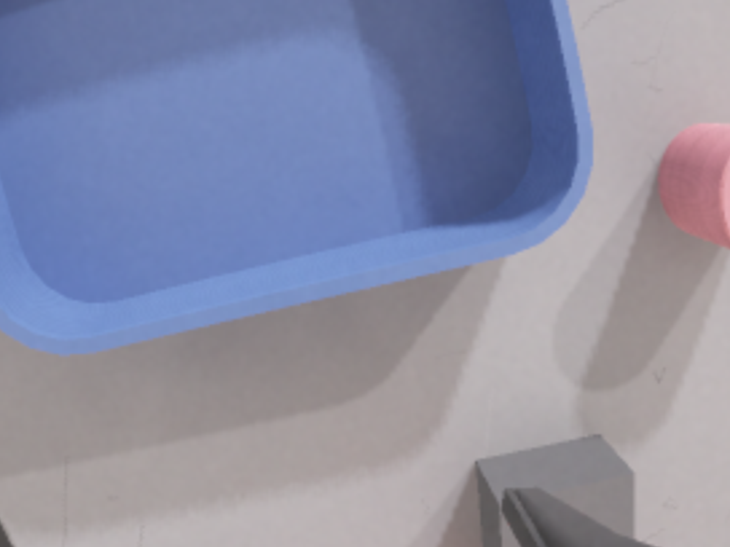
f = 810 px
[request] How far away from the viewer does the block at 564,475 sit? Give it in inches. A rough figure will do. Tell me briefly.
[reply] It's 7 inches away.
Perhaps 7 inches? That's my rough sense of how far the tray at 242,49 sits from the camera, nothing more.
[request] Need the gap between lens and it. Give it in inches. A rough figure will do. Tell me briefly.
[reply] Maybe 6 inches.
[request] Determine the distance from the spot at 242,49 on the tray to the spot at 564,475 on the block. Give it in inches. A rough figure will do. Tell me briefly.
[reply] The distance is about 5 inches.
